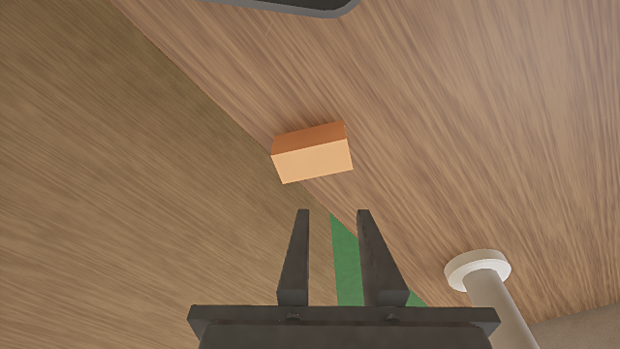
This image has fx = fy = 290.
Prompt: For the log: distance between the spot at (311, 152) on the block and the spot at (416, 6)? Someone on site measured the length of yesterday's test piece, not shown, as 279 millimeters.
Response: 143 millimeters

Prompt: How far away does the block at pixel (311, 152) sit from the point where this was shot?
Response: 265 millimeters

